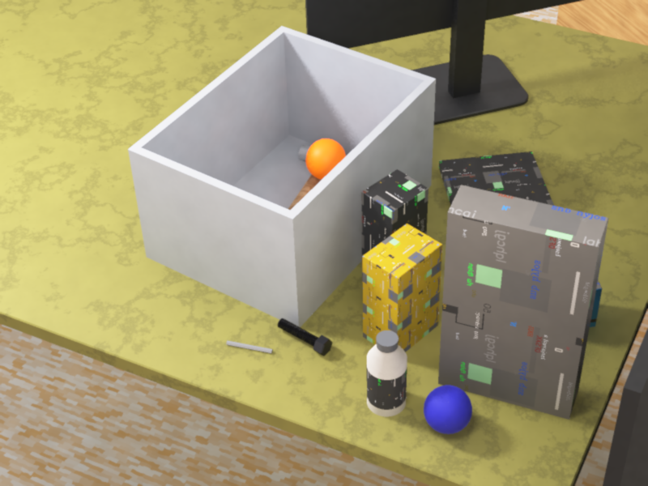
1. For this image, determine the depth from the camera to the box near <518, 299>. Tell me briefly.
Close to 1.58 m.
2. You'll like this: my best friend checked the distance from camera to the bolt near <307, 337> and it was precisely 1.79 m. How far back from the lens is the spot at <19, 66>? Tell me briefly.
Depth: 2.37 m.
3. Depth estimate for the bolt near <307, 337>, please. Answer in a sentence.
It's 1.79 m away.
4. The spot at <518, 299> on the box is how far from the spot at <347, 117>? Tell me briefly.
0.61 m
